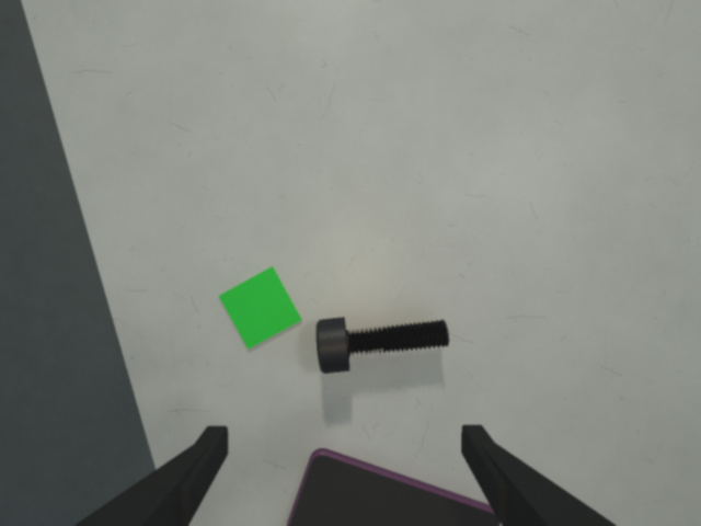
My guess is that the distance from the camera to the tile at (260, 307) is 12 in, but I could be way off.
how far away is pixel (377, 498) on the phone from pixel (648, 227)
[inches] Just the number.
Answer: 11.4
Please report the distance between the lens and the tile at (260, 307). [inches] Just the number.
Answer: 10.7
